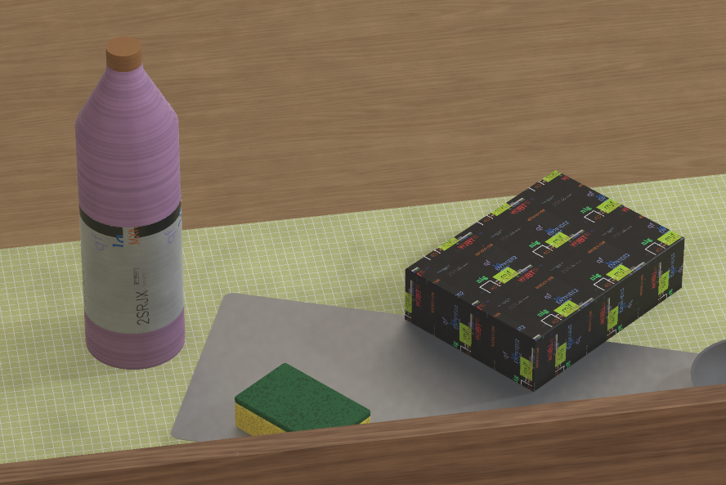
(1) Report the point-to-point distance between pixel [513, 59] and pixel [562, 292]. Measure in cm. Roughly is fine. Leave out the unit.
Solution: 188
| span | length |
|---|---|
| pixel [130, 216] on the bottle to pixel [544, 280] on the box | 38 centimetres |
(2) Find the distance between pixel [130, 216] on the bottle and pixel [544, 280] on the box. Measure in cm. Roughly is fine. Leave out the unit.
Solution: 38
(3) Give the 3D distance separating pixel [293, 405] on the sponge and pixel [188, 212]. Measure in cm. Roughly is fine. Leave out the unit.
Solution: 170
